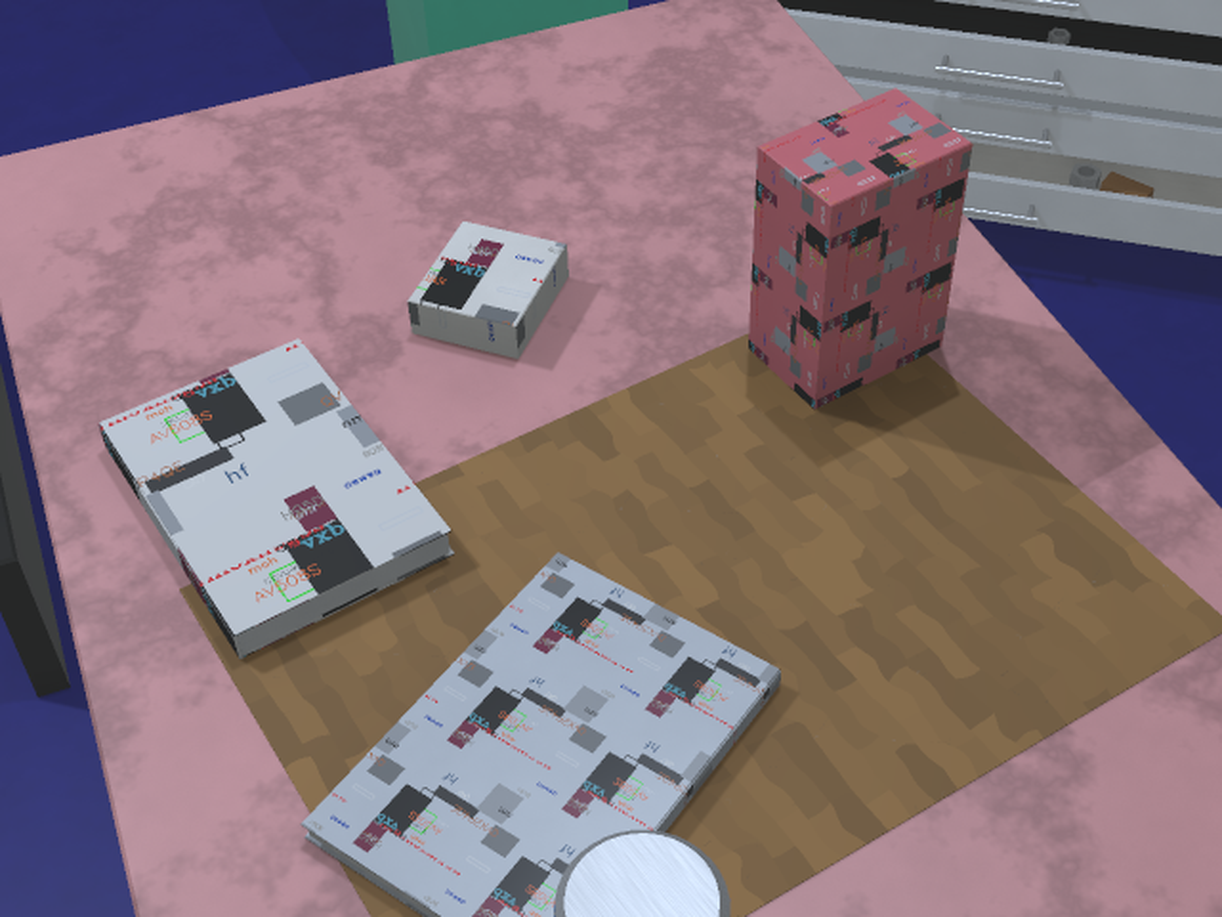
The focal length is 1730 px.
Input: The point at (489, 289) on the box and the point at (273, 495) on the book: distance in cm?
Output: About 19.4 centimeters.
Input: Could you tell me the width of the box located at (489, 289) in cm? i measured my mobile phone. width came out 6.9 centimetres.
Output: About 7.7 centimeters.
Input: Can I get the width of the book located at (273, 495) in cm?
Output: About 12.8 centimeters.
